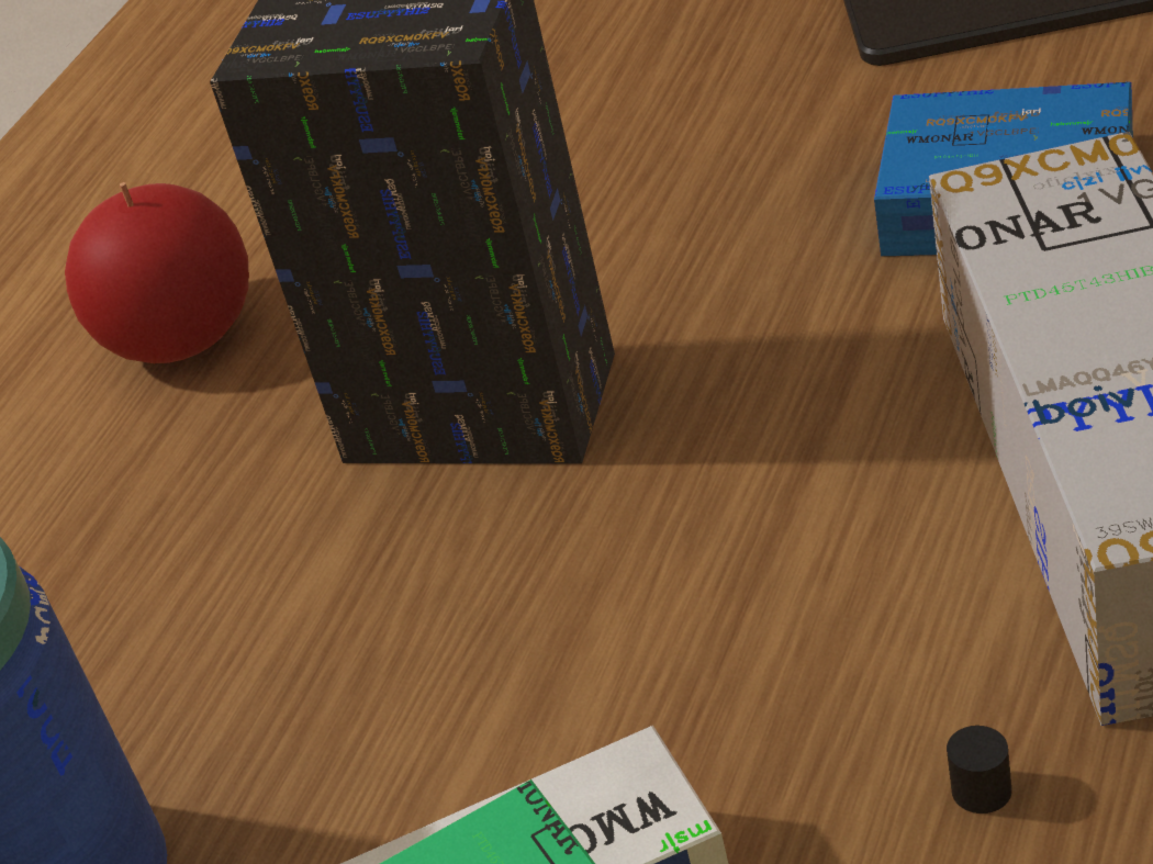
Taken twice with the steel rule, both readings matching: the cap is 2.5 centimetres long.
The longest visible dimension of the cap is 2.5 centimetres.
